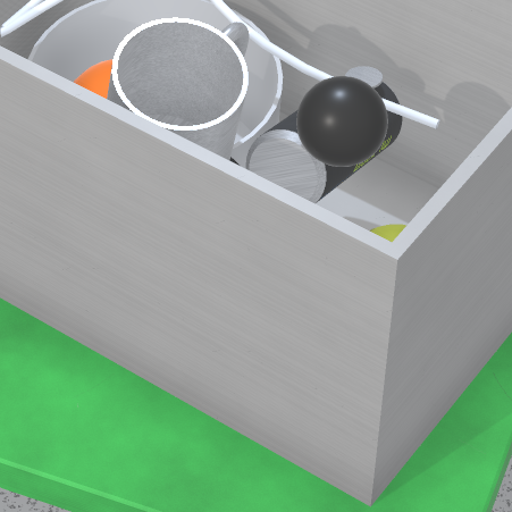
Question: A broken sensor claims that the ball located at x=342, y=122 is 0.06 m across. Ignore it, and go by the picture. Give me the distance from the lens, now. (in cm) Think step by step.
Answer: True size ~ 5.3 cm
Opposite edges: (296, 121), (387, 121)
Apparent size = 387 - 296 = 91 px
Focal length ~ 2350 px
Depth = focal length * true size / apparent size = 2350 * 5.3 / 91 = 136.9 cm
